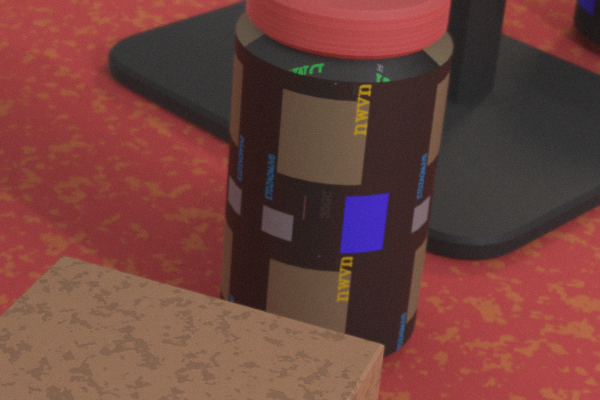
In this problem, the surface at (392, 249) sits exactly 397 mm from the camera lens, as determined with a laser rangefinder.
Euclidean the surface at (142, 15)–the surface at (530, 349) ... 255 mm
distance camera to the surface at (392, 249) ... 397 mm
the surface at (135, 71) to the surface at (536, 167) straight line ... 149 mm
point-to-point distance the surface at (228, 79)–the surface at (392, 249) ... 173 mm
